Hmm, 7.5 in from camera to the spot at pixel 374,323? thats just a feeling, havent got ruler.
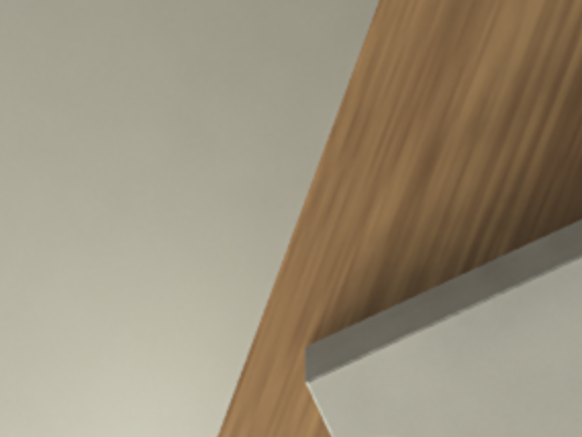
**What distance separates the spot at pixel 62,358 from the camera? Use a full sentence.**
The spot at pixel 62,358 is at a depth of 42.7 in.

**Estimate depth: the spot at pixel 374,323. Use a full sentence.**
The depth of the spot at pixel 374,323 is 9.2 in.

